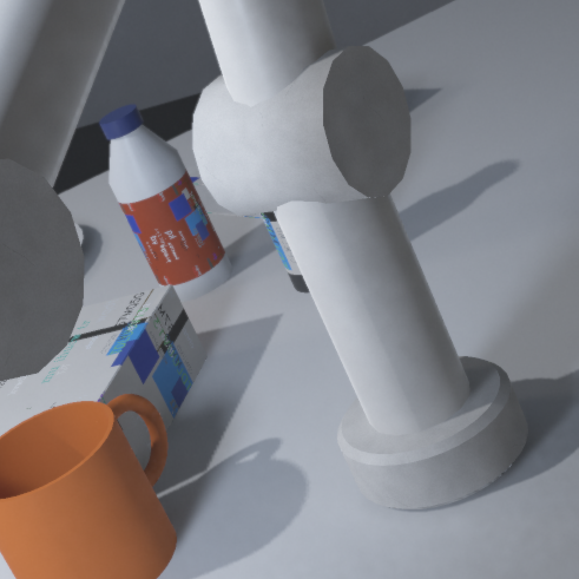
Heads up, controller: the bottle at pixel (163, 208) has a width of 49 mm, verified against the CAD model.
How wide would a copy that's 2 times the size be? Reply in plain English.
That comes to 98 mm.
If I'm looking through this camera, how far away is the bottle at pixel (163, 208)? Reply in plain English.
928 mm.
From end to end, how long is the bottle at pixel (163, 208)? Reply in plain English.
134 mm end to end.
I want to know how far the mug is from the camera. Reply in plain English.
The camera is 654 mm from the mug.
